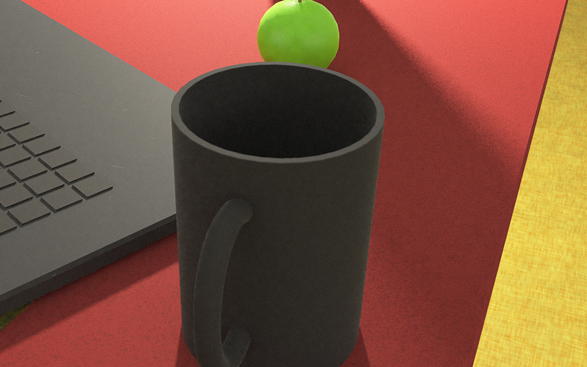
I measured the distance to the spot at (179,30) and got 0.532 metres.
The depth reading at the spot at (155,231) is 0.329 metres.
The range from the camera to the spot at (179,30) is 0.532 metres.
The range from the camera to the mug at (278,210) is 0.227 metres.
